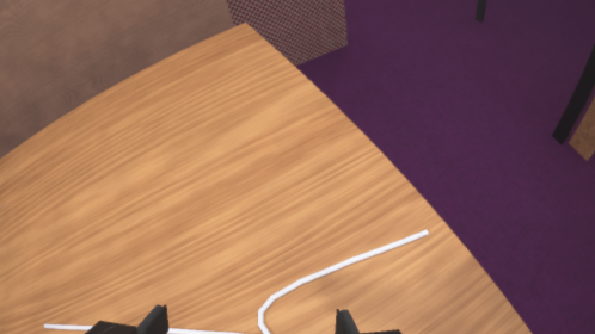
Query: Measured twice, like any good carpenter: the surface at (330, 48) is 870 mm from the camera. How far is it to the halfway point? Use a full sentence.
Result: Going by the figure you gave, it's 435 mm.
